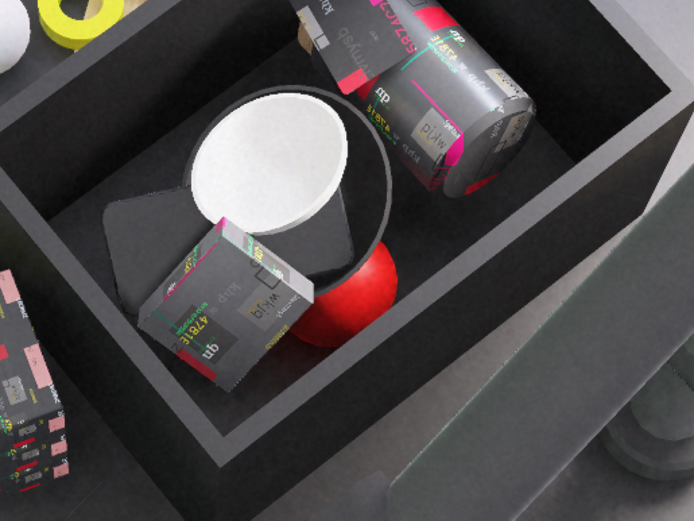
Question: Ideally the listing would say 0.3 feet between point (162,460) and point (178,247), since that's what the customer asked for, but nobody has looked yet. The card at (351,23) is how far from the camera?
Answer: It's 6.1 feet away.

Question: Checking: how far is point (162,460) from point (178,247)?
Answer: Around 0.4 feet.

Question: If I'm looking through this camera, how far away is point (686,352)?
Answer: The camera is 5.7 feet from point (686,352).

